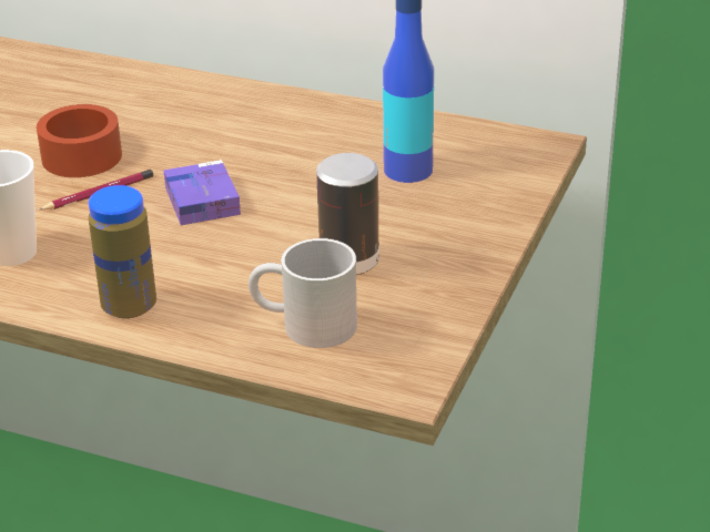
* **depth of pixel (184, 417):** 2.6 metres
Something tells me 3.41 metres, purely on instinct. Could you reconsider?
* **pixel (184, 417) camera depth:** 2.6 metres
